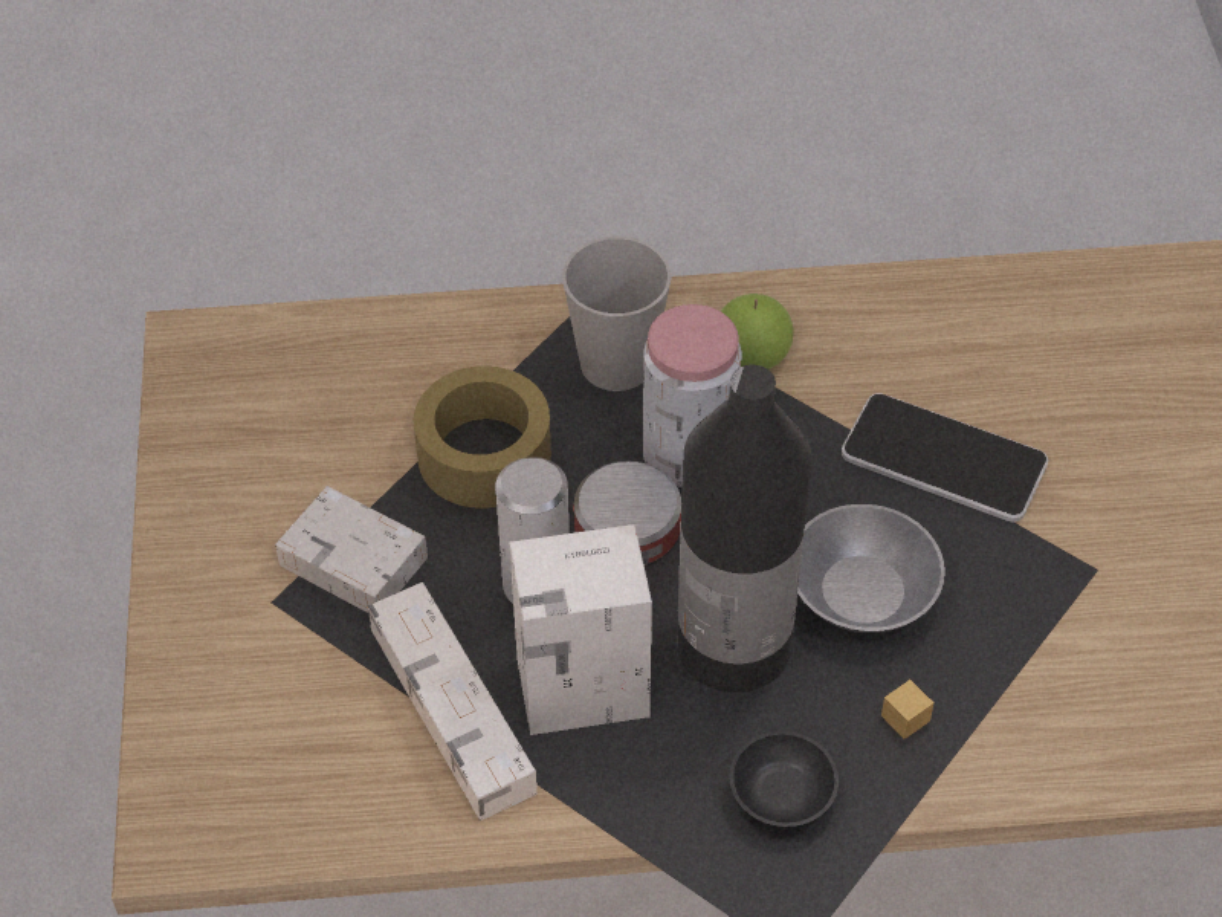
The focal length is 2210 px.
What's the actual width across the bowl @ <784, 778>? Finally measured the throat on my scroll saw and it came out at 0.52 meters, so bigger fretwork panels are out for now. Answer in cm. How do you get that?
Distance from the camera ≈ 160.1 cm
Edges: (730, 778), (837, 778)
Span in the image = 837 - 730 = 107 px
Real span = distance from the camera * span in the image / focal length = 160.1 * 107 / 2210 = 7.8 cm
